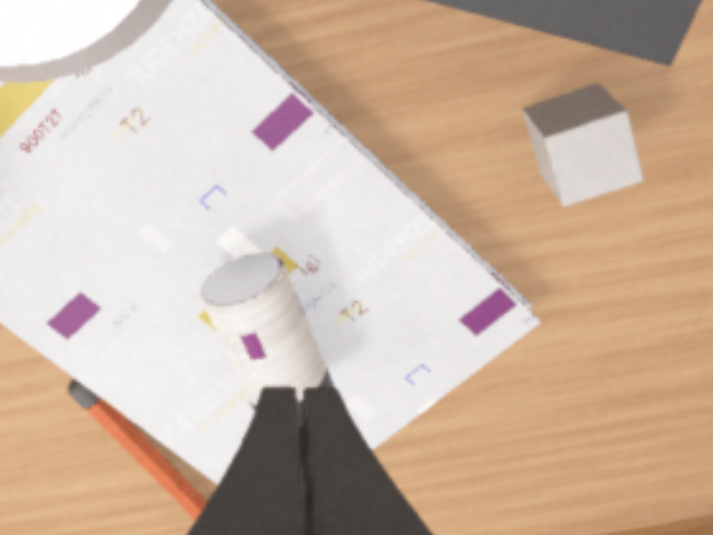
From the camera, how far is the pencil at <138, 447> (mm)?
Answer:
314
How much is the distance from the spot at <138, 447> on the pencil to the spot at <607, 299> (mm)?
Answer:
162
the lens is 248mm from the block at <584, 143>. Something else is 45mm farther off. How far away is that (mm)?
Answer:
293
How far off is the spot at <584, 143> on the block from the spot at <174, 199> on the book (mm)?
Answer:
112
